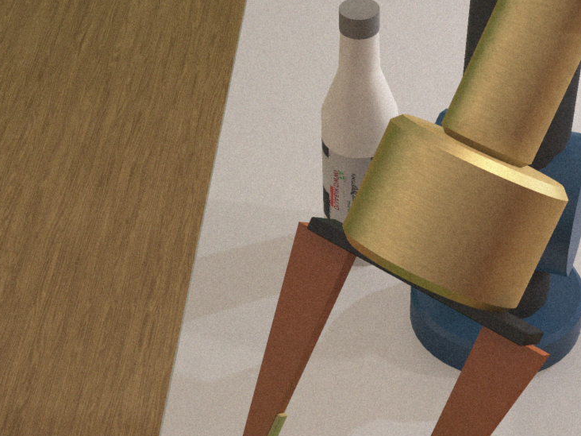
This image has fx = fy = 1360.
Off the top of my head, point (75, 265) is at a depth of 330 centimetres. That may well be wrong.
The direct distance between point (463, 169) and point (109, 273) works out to 202.8 centimetres.
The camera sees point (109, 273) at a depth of 250.6 centimetres.
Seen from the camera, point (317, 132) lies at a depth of 126.3 centimetres.
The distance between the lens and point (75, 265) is 252.6 centimetres.
